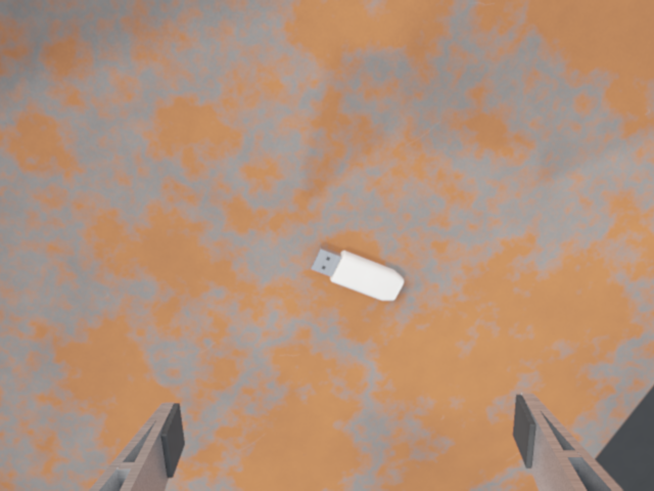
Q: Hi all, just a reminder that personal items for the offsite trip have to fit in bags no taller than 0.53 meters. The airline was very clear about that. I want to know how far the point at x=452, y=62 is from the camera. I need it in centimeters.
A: 28.1 centimetres
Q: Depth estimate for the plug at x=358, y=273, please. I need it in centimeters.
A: 31.1 centimetres
